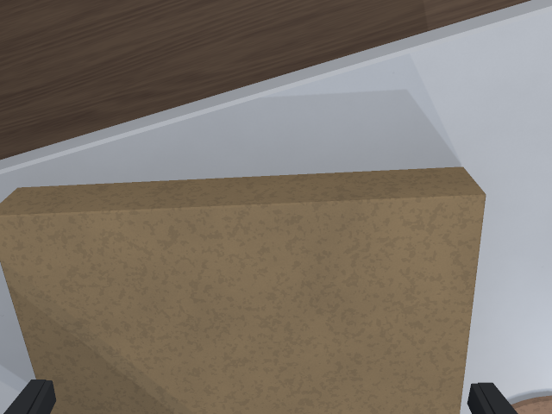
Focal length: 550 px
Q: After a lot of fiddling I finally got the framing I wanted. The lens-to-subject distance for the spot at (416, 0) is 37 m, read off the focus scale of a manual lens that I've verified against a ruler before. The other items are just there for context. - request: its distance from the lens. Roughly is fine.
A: That 37 m doesn't fit this picture. I'd estimate 37 inches.
